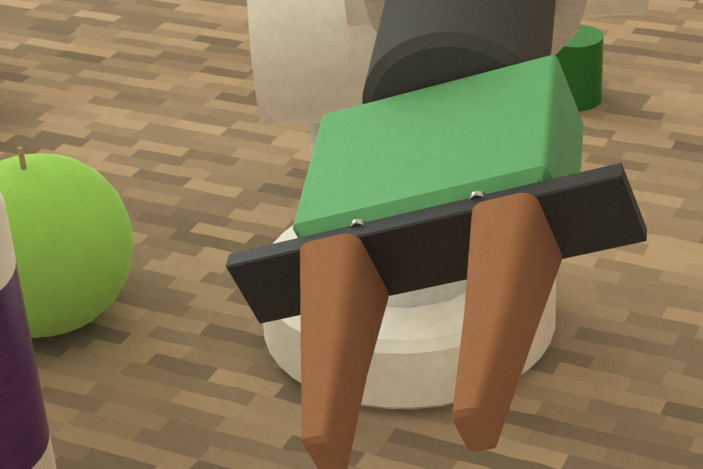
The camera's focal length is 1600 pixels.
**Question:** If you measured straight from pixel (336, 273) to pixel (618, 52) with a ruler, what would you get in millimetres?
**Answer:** ~563 millimetres.

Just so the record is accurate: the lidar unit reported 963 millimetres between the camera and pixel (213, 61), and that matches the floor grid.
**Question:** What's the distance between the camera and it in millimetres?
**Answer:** 963 millimetres.

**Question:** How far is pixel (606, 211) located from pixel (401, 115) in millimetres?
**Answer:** ~77 millimetres.

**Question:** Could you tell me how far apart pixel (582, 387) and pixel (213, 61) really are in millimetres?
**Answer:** ~385 millimetres.

